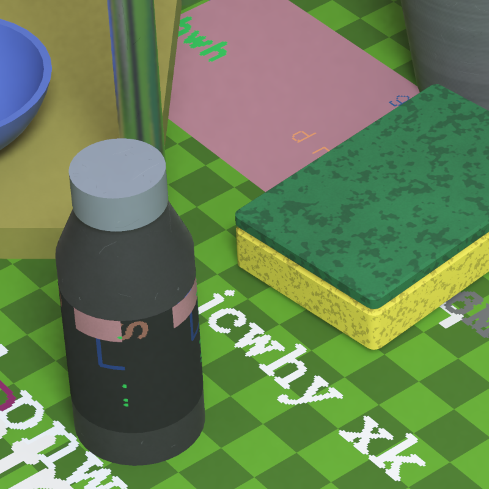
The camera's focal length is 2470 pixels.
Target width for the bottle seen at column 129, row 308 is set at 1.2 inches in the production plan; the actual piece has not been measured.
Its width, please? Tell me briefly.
The bottle seen at column 129, row 308: about 1.7 inches.
